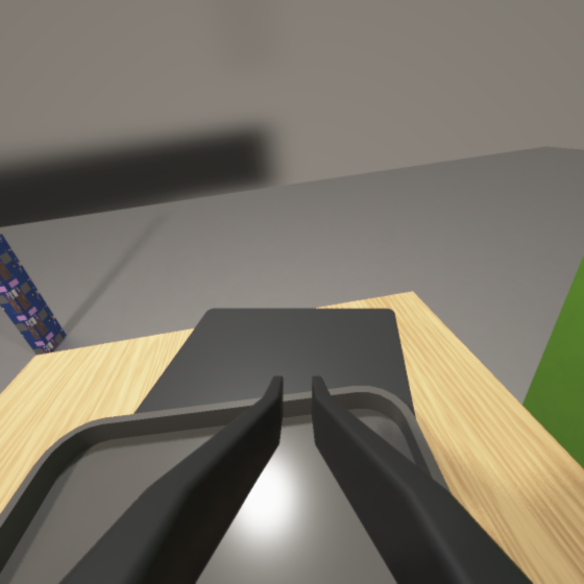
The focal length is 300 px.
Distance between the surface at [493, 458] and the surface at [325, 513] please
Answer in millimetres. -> around 127 mm
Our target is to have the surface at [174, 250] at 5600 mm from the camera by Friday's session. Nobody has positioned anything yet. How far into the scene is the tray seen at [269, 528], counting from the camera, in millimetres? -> around 192 mm
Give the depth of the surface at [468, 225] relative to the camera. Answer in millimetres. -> around 2269 mm
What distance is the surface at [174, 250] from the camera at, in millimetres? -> around 2555 mm
